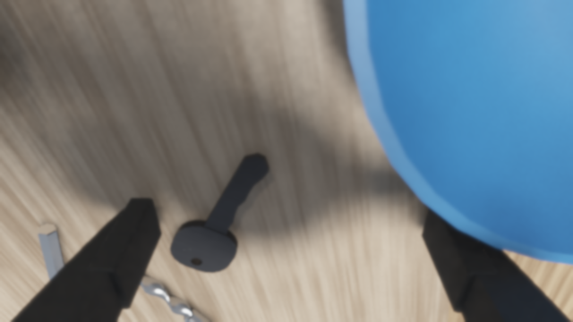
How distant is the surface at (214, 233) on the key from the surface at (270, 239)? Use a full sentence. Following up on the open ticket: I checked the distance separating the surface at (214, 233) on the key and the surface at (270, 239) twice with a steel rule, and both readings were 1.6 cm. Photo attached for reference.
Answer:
As the crow flies, the surface at (214, 233) on the key to the surface at (270, 239) is 1.6 cm.
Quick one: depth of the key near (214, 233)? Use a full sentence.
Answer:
The key near (214, 233) has a depth from the camera of 9.6 cm.
